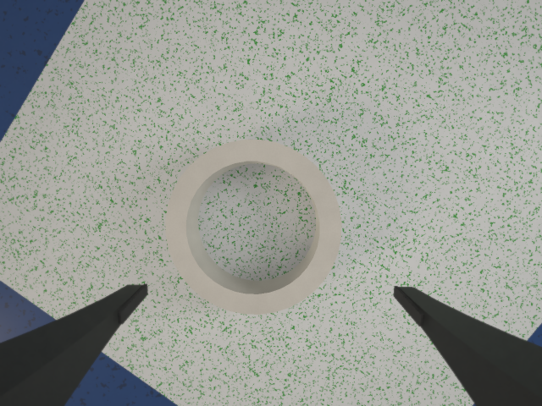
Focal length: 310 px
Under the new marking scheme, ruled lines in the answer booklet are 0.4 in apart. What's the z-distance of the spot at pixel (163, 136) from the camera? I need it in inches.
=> 7.8 in
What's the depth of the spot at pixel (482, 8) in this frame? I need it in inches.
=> 7.2 in
